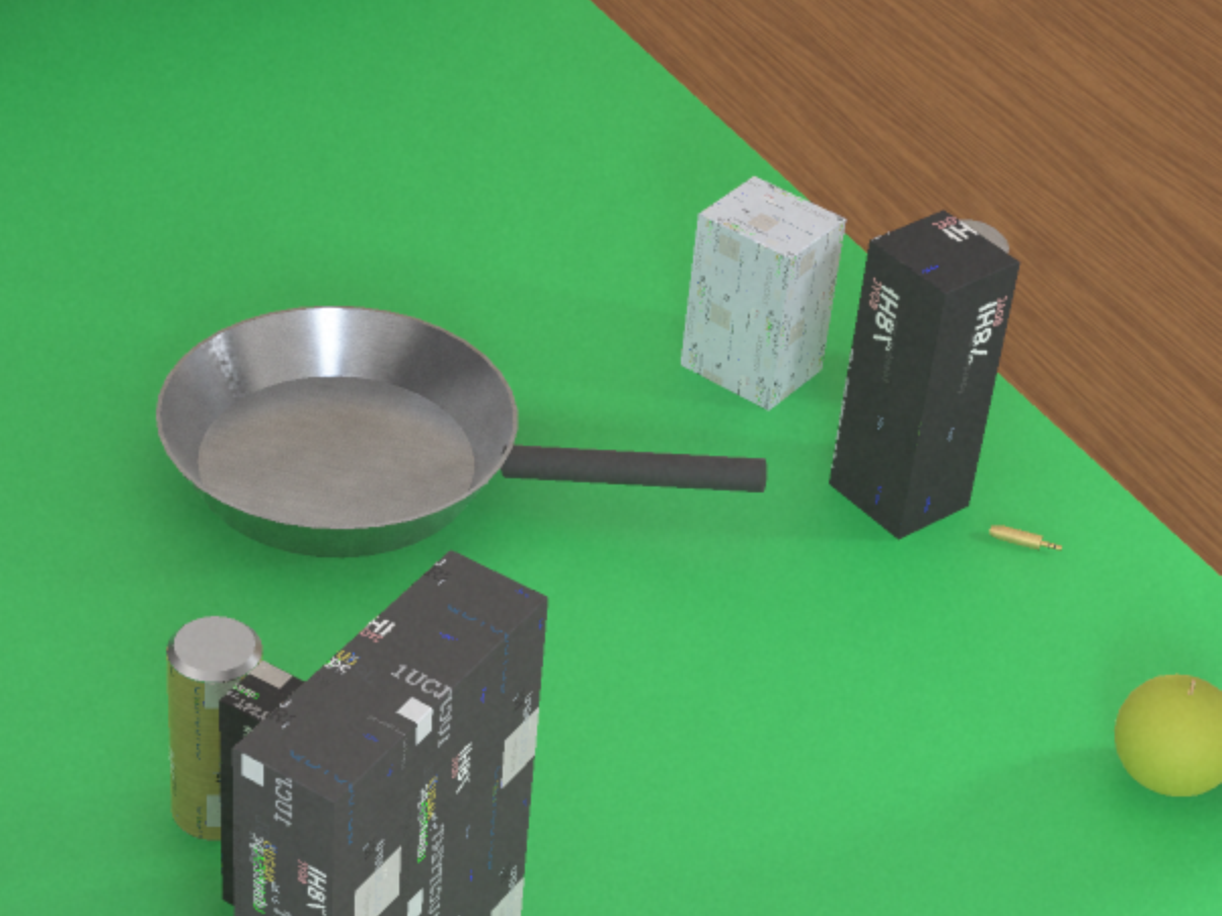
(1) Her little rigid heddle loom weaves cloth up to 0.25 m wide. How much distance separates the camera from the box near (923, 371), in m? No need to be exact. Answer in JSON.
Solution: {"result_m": 1.8}
